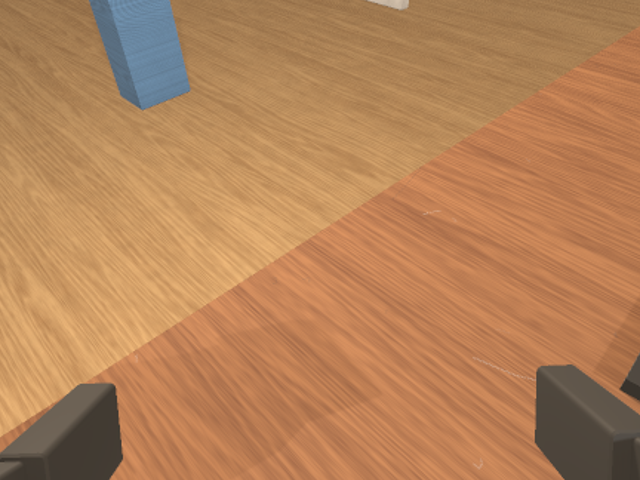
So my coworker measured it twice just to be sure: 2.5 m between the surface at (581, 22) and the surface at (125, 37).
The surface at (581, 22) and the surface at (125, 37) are 2.5 m apart.
